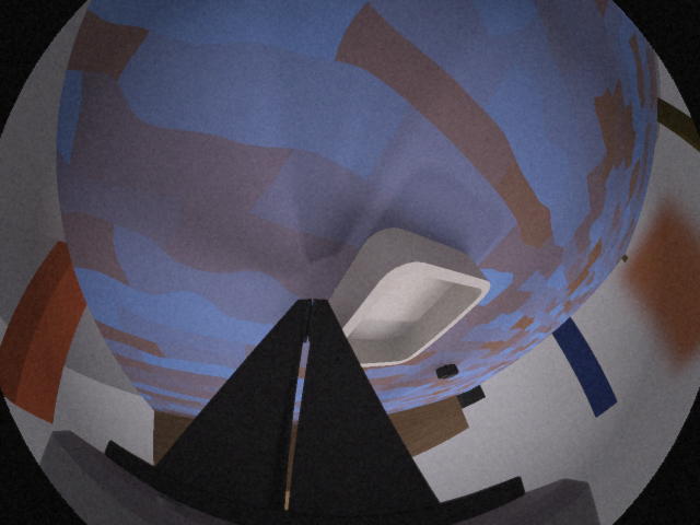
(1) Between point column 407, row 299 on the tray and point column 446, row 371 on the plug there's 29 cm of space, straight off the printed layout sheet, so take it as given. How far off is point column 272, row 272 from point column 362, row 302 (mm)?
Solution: ~54 millimetres.
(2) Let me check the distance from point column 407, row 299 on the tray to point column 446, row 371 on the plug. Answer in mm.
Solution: 290 millimetres.
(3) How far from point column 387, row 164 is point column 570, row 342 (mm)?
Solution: ~2731 millimetres.
